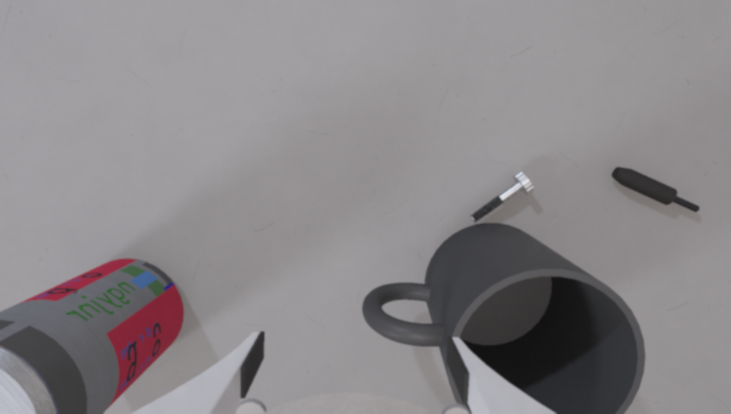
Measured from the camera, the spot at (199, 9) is 10 in away.
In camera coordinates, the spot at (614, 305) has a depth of 7 in.
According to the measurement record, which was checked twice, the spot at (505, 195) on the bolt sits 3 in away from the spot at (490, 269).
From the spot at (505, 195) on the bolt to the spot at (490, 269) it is 3 in.
